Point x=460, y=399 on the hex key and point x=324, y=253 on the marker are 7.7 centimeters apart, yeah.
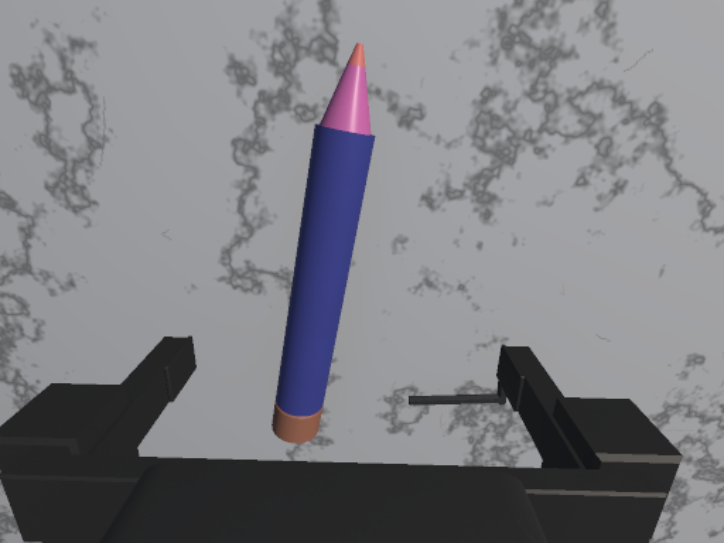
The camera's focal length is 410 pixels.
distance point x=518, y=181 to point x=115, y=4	12.3 centimeters.
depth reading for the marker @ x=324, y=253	11.8 centimeters.
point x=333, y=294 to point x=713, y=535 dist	19.7 centimeters.
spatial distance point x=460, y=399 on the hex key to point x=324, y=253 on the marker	7.7 centimeters.
